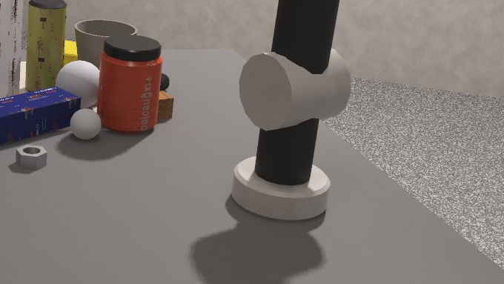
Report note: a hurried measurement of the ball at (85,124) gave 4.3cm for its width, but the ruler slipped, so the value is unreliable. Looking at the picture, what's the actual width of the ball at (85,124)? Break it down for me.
Distance ≈ 118.2 cm
Edges: (70, 123), (101, 123)
Size in pixels = 101 − 70 = 31 px
Focal length ≈ 930 px
Physical size = distance × size in pixels ÷ focal length = 118.2 × 31 ÷ 930 = 3.9 cm
